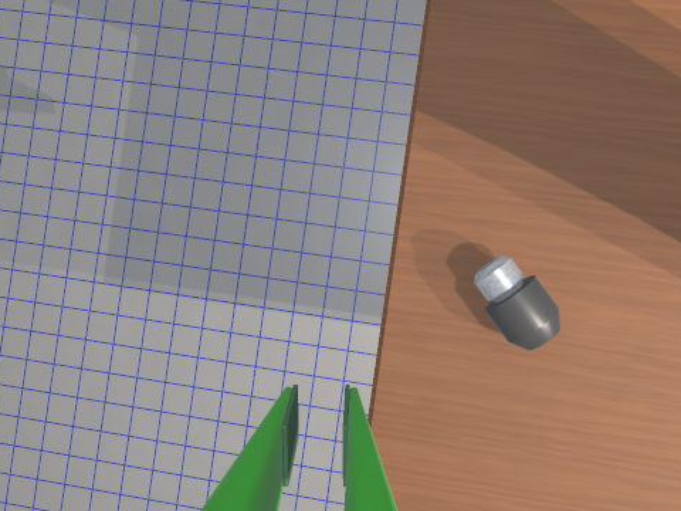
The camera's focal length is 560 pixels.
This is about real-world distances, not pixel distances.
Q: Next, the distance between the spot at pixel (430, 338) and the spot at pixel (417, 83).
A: 109 millimetres
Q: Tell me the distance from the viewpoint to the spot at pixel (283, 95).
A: 920 millimetres
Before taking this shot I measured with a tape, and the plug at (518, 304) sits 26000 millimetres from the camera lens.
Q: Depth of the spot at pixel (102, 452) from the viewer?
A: 942 millimetres
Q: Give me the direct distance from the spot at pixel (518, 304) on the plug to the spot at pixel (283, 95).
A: 783 millimetres
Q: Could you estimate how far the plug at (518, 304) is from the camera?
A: About 208 millimetres, going by the photo. Is 26000 millimetres a typo?
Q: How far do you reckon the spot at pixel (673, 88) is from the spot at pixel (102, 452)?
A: 978 millimetres
